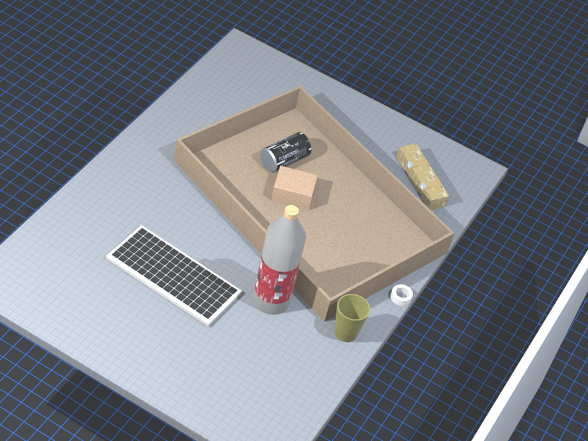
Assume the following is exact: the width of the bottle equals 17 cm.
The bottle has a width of 17 cm.
